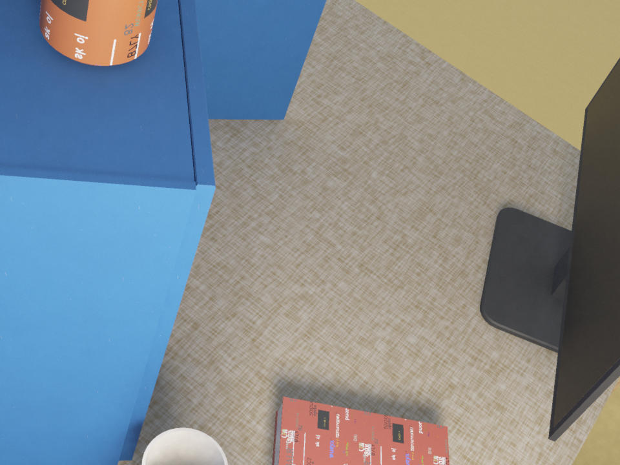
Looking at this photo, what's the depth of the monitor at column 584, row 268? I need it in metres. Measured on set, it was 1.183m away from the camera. 1.183m.
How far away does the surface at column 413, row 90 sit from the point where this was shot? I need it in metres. 1.519m.
